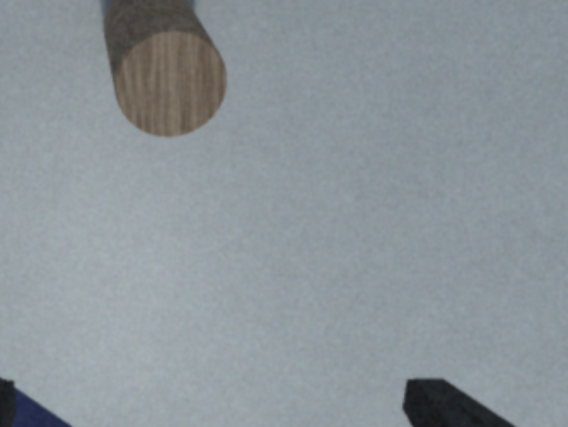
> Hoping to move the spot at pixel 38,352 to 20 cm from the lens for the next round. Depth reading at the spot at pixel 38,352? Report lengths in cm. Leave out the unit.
35.4
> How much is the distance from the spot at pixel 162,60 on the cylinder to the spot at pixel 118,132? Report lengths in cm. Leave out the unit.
8.7
